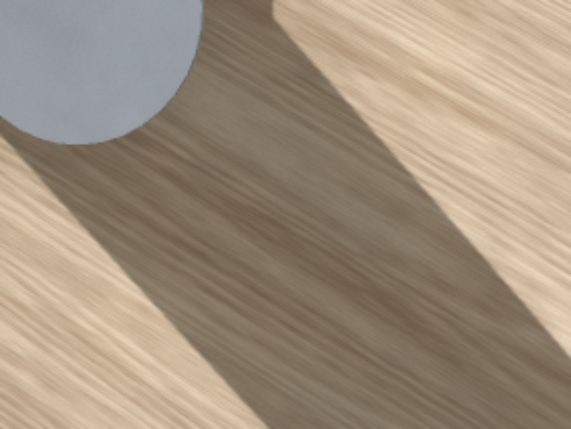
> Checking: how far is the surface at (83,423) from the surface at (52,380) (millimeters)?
19
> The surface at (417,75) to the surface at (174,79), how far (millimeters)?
76
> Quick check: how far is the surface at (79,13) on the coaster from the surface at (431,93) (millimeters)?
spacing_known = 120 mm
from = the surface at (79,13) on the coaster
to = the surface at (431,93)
120
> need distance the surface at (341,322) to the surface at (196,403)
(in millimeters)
59
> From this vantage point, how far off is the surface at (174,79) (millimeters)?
321
